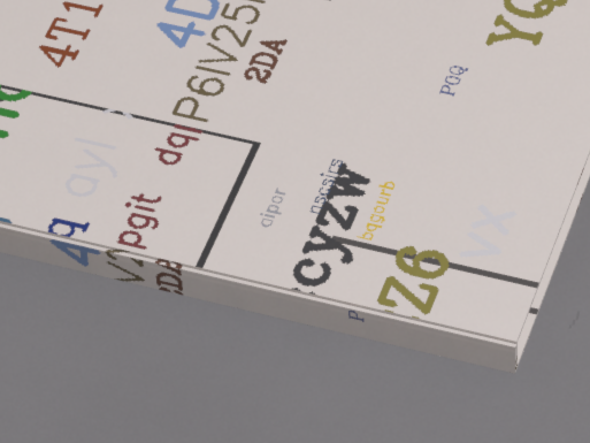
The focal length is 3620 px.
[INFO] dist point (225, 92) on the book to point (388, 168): 2 inches.
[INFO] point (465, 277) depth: 35 inches.
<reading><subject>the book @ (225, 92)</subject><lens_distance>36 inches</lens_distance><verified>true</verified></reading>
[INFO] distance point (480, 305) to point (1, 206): 5 inches.
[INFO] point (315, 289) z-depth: 34 inches.
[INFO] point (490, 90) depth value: 36 inches.
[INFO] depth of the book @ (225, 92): 36 inches.
